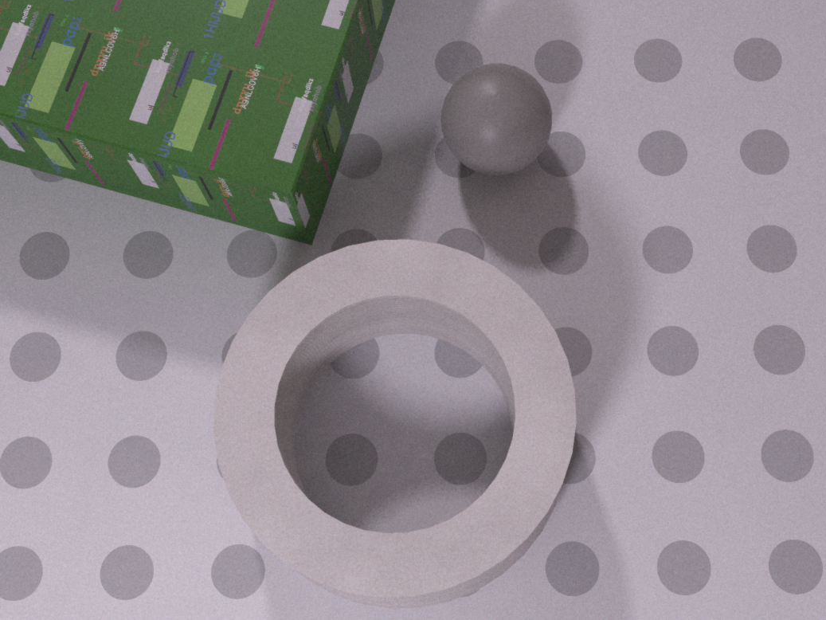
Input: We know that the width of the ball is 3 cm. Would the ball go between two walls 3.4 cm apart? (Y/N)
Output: Y
